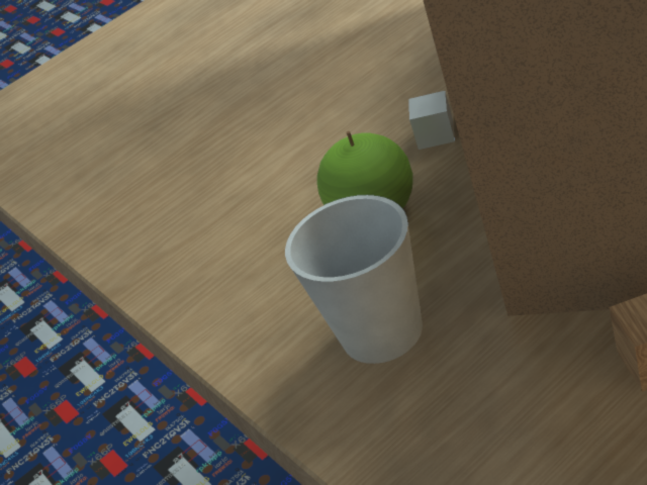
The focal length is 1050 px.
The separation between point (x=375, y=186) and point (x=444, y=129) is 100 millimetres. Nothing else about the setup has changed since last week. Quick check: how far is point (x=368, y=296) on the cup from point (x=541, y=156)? 114 millimetres
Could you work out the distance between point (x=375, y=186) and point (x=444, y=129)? 100 millimetres
